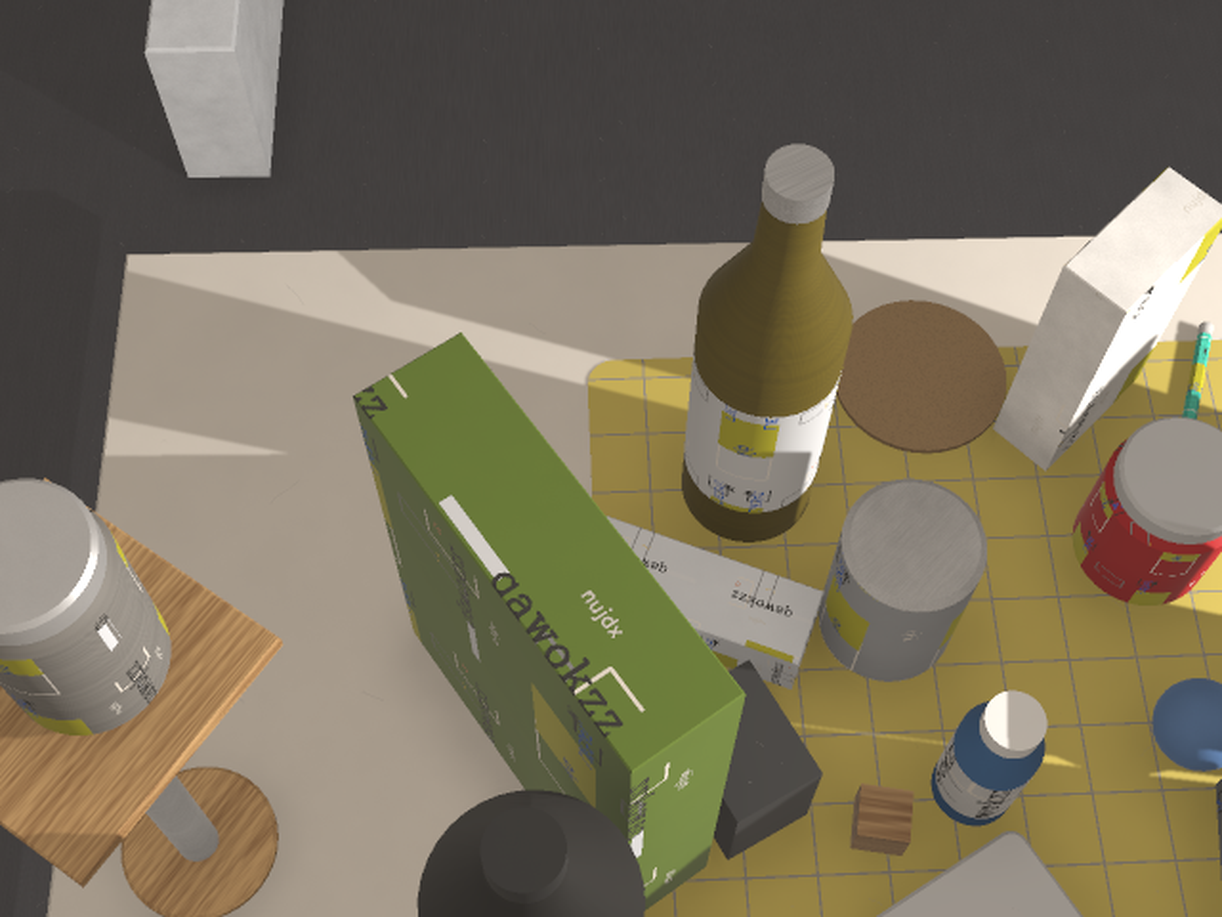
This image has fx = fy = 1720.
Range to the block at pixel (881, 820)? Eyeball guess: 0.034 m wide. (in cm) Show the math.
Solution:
Real size ≈ 2.8 cm
Endpoints: (854, 817), (909, 822)
Apparent size = √((909 - 854)² + (822 - 817)²) = 55 px
Depth = focal length × real size / apparent size = 1720 × 2.8 / 55 = 87.6 cm
